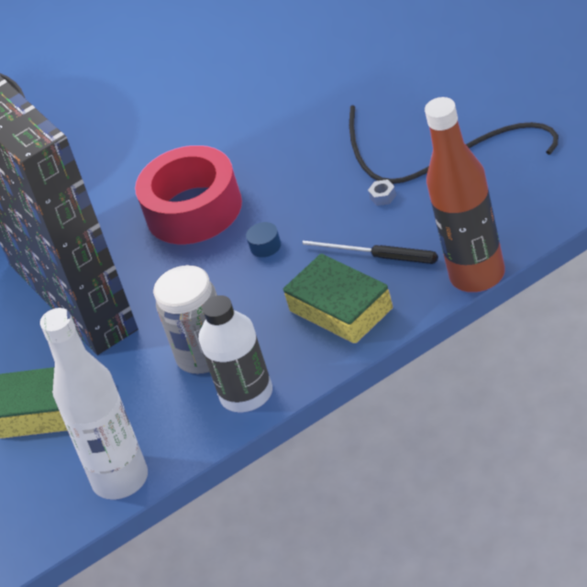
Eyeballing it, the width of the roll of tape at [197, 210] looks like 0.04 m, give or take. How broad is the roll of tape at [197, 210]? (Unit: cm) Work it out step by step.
Distance from the camera ≈ 255.6 cm
Edges: (142, 210), (234, 179)
Size in the image = √((234 − 142)² + (210 − 179)²) = 97 px
Focal length ≈ 2290 px
Real size = distance from the camera × size in the image / focal length = 255.6 × 97 / 2290 = 10.8 cm
